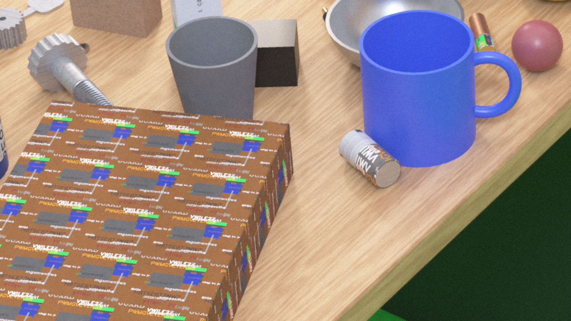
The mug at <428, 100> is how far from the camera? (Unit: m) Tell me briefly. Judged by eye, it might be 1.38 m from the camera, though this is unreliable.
The mug at <428, 100> is at a depth of 1.61 m.

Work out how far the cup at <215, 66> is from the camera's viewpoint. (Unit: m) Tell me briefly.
The cup at <215, 66> has a depth from the camera of 1.64 m.

